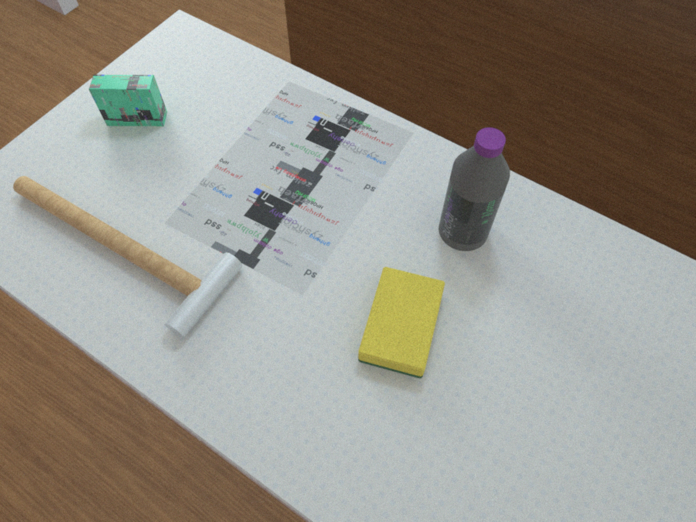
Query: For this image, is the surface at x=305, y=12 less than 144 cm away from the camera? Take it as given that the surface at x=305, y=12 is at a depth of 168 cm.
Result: no
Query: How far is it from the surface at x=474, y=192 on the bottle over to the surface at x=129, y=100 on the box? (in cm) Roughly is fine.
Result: 67 cm
